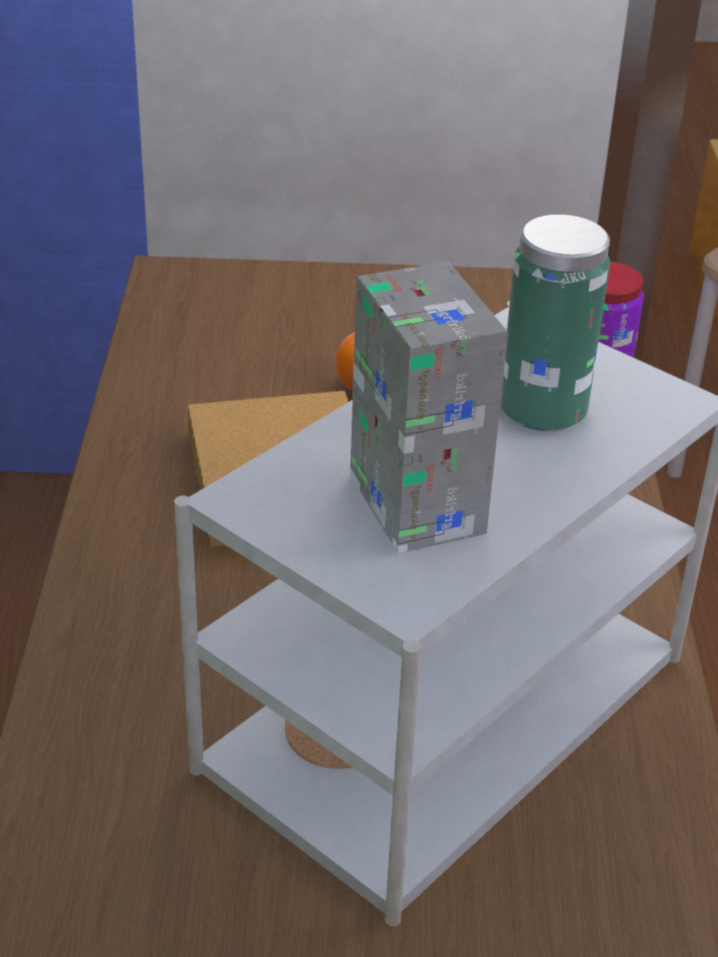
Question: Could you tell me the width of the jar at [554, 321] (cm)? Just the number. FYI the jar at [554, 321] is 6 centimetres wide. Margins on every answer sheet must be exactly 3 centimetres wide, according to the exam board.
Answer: 6

